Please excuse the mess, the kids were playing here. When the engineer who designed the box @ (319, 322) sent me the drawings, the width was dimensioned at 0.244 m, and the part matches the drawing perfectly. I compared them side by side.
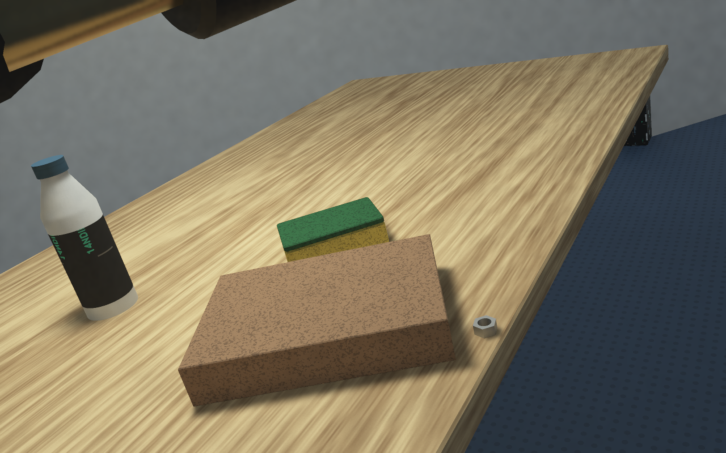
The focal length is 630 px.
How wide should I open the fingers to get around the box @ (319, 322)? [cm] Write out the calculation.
Real size: about 24.4 cm (from the question)
No estimate is needed, so the answer is 24.4 cm.
